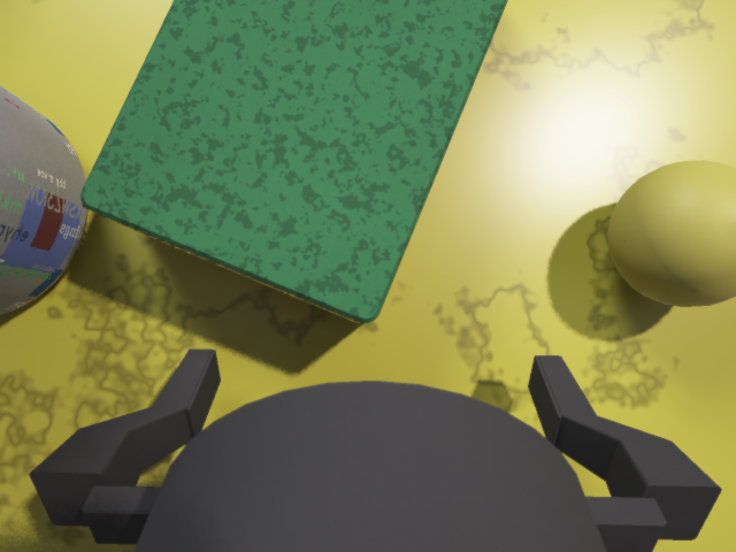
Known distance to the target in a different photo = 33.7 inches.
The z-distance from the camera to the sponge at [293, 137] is 4.9 inches.
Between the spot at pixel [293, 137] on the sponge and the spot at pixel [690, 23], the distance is 5.5 inches.
